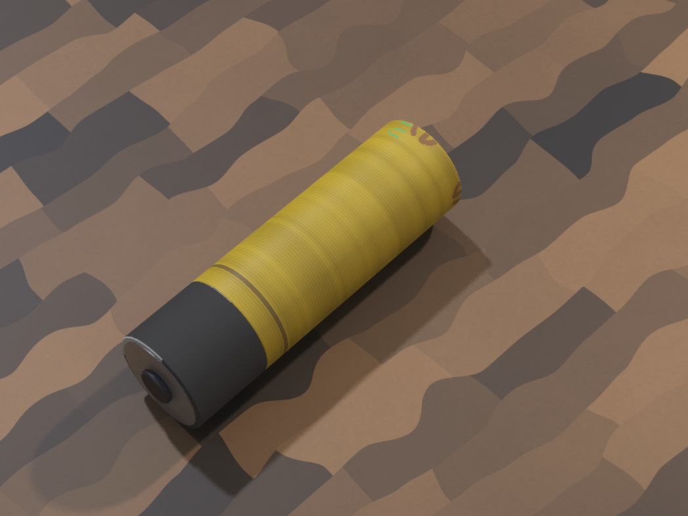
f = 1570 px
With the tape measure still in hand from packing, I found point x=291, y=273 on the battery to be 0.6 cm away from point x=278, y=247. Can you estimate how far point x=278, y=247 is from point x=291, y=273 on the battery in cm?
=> 0.6 cm.
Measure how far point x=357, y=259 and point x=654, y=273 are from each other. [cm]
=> 6.4 cm.
